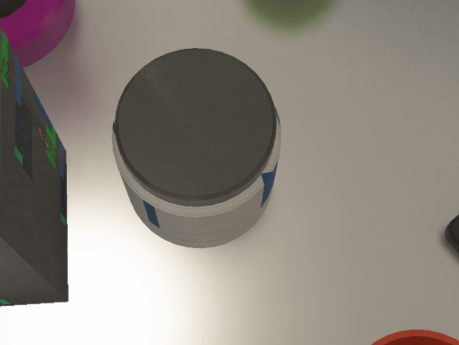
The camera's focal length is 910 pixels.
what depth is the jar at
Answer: It's about 0.439m away.
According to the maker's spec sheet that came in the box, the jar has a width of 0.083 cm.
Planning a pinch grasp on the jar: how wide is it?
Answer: About 0.083m, going by the photo. Is 0.083 cm a typo?
